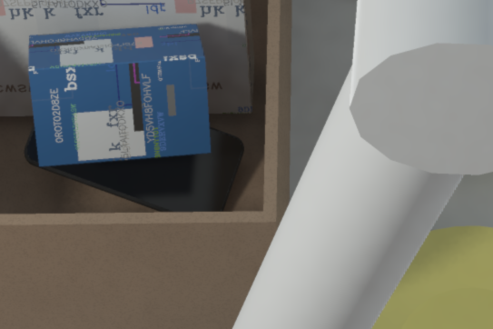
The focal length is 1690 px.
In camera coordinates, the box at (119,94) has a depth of 1.15 meters.
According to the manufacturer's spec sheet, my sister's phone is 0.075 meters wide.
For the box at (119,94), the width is 0.12 meters.
